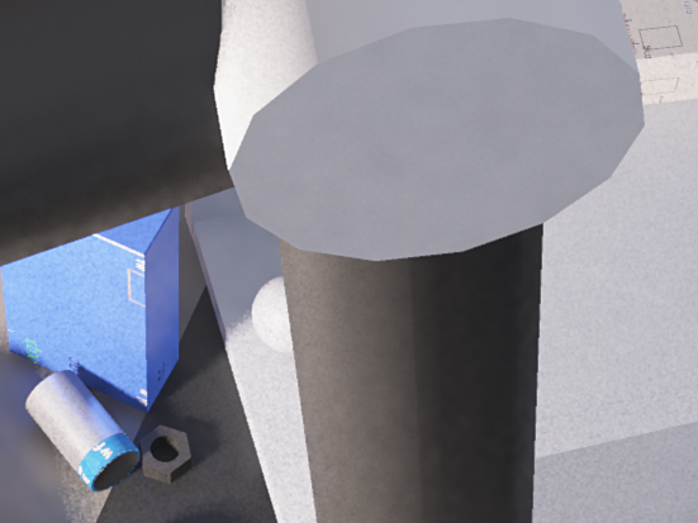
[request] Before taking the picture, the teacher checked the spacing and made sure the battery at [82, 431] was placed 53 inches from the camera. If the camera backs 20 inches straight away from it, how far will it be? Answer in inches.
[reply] 73 inches
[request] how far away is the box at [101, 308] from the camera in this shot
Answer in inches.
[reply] Around 51.8 inches
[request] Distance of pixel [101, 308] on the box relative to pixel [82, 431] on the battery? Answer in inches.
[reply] Around 2.9 inches
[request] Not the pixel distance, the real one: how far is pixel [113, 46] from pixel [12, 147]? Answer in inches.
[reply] Around 1.4 inches
